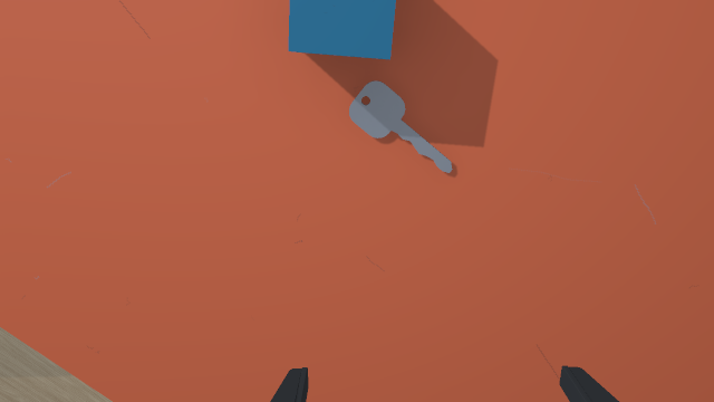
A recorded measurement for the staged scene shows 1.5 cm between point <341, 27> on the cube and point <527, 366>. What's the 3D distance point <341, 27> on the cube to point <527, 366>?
I think there's been a mix-up: it looks like 19.7 cm, not 1.5 cm.
